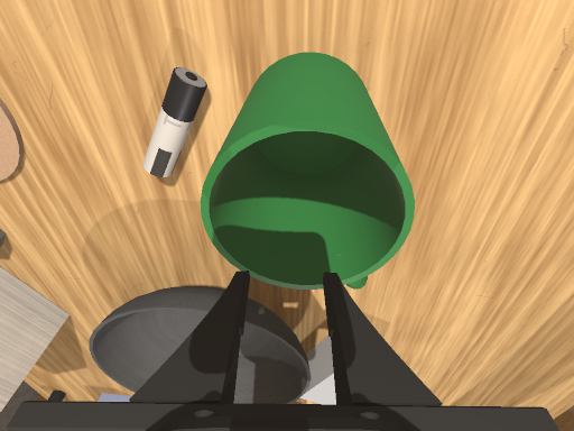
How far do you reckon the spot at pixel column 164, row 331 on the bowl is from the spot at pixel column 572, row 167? 37.1 centimetres
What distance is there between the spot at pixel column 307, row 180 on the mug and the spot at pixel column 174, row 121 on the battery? 8.5 centimetres
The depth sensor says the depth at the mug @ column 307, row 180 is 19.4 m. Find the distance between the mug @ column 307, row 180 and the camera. 19.4 m can't be right. It looks like about 19.4 centimetres.
